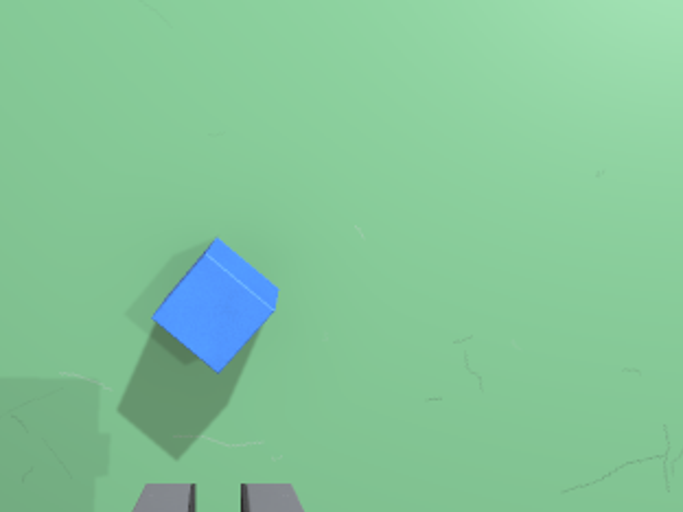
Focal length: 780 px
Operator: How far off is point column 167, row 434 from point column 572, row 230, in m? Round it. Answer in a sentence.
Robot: The distance is about 0.15 m.
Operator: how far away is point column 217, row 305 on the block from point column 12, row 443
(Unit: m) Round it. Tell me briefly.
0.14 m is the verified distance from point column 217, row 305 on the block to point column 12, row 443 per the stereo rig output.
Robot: According to the information above, 0.14 m.
